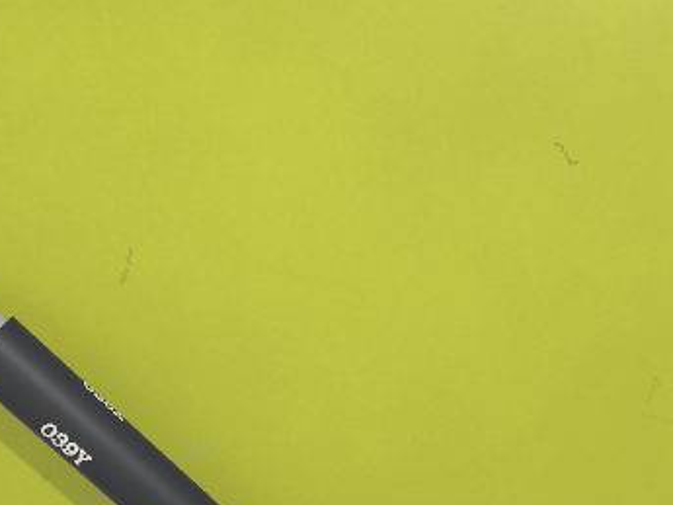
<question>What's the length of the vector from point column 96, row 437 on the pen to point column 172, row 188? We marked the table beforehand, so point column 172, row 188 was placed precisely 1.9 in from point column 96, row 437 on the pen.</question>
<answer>1.9 in</answer>
